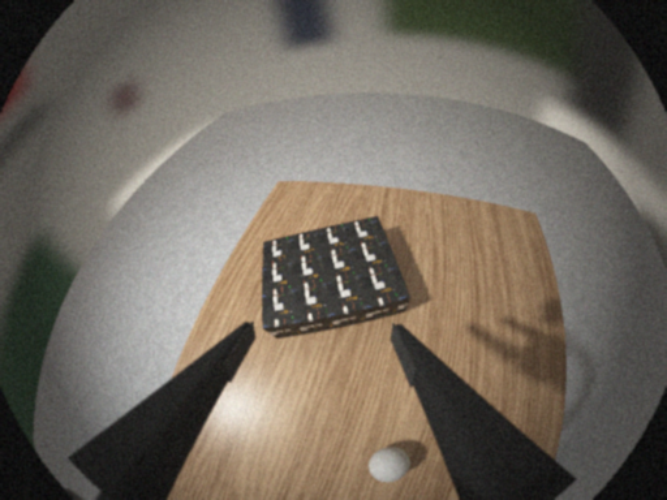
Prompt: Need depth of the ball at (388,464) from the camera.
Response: That's 185 millimetres.

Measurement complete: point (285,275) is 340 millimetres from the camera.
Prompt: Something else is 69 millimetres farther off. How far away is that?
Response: It works out to 409 millimetres.

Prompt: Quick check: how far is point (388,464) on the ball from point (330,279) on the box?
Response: 267 millimetres

